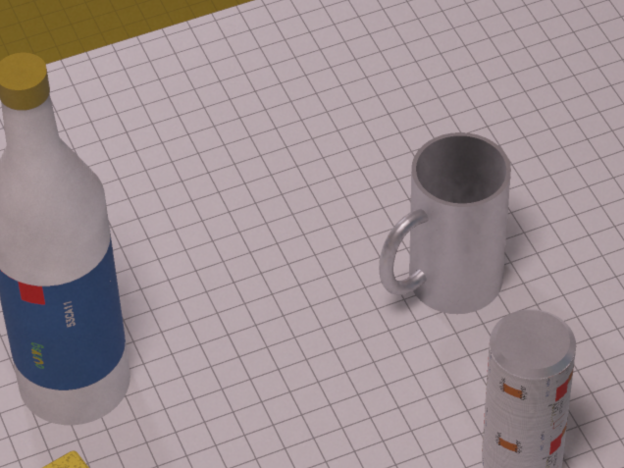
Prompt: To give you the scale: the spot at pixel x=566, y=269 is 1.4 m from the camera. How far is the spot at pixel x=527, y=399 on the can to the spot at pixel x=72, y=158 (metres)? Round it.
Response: 0.3 m

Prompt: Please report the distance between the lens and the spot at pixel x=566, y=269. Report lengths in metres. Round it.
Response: 1.4 m

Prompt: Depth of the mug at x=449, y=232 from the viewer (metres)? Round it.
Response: 1.3 m

